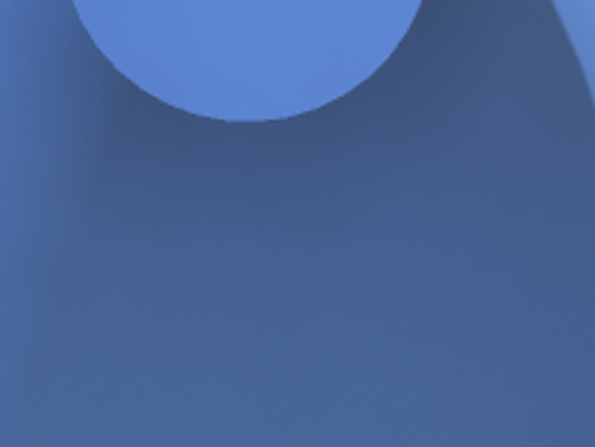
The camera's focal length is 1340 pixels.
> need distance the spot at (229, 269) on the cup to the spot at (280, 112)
3.6 centimeters.
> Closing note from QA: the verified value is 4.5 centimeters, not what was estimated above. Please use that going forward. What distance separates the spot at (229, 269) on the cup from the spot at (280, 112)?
4.5 centimeters.
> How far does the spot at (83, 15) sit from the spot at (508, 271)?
9.4 centimeters.
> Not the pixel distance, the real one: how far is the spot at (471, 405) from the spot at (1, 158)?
7.1 centimeters.
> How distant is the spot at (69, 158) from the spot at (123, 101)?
2.7 centimeters.
